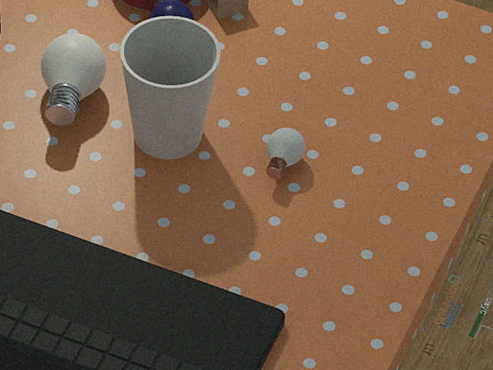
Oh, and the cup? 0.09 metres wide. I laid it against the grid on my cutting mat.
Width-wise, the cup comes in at 0.09 metres.
